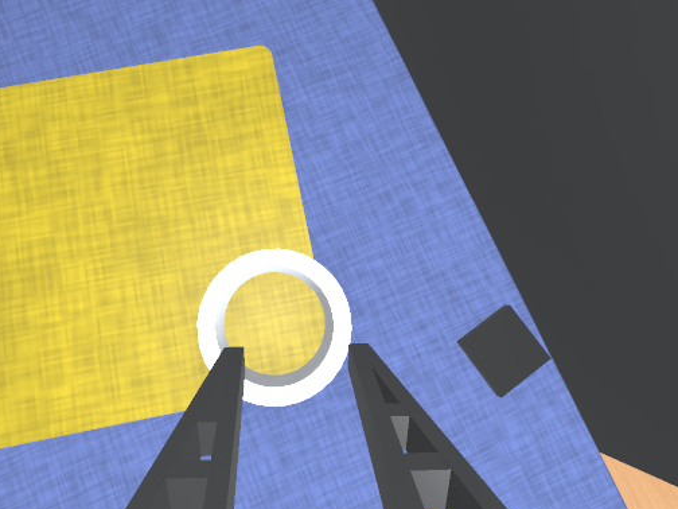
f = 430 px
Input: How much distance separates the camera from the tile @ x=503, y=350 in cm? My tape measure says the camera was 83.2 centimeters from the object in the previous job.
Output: Around 34.3 cm.
